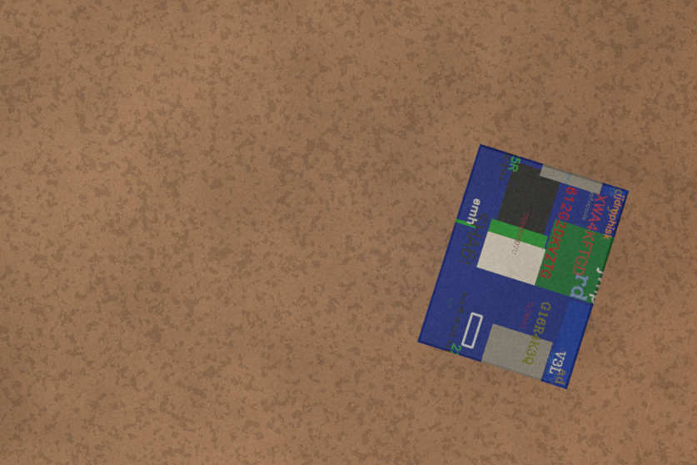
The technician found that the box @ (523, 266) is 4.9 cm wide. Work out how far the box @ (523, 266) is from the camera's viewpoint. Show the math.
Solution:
True size ≈ 4.9 cm (your figure)
Edges: (449, 243), (597, 289)
Apparent size = √((597 - 449)² + (289 - 243)²) = 155 px
Focal length ≈ 1540 px
Depth = focal length × true size / apparent size = 1540 × 4.9 / 155 = 48.7 cm
